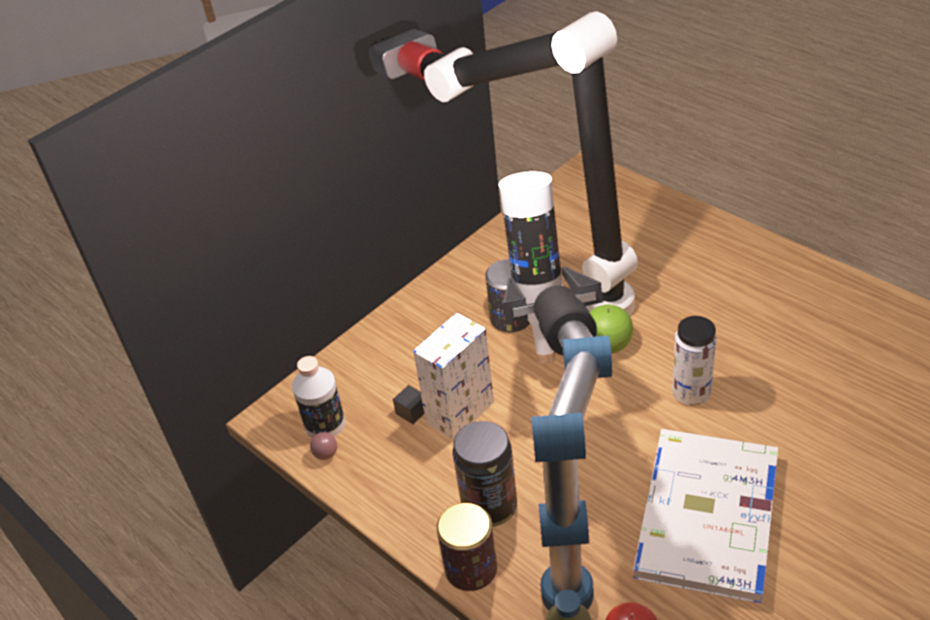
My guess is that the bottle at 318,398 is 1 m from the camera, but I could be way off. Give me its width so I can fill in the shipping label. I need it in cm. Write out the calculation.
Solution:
Distance ≈ 161.8 cm
Edge pixels: (297, 403), (337, 391)
Size in the image = √((337 - 297)² + (403 - 391)²) = 42 px
Focal length ≈ 1060 px
Physical size = distance · size in the image / focal length = 161.8 · 42 / 1060 = 6.4 cm
